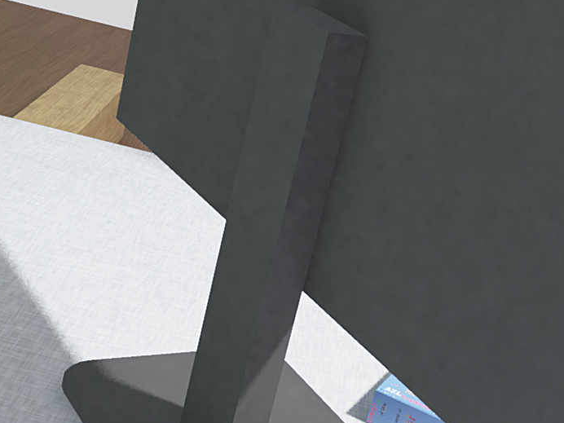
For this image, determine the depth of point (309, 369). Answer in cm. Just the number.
81.7
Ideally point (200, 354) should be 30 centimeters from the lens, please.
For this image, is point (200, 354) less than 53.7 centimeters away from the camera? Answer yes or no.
no
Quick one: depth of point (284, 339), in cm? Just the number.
63.2
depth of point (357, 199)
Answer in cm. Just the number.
58.2
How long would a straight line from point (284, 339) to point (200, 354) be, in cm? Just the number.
6.5
